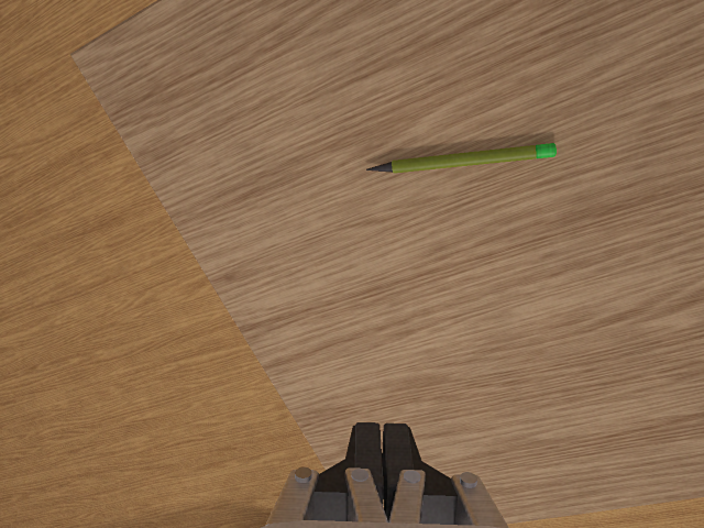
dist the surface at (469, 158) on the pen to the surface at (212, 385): 119.9 centimeters
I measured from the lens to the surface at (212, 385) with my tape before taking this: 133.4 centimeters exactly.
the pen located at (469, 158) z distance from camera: 37.8 centimeters
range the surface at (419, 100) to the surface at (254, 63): 11.9 centimeters
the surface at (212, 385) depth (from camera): 133.4 centimeters
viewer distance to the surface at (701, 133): 35.1 centimeters
